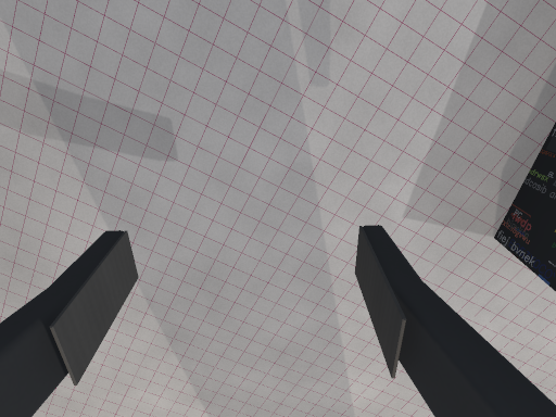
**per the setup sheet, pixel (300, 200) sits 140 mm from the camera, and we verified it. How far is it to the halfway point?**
70 mm.

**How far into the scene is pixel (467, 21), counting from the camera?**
113 mm.

